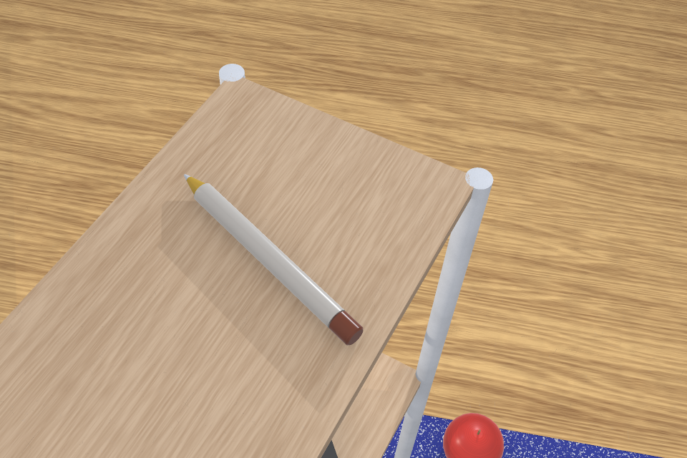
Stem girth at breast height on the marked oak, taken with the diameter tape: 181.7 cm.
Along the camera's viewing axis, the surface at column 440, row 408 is 181.2 cm out.
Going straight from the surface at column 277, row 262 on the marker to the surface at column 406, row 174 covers 10.7 cm.
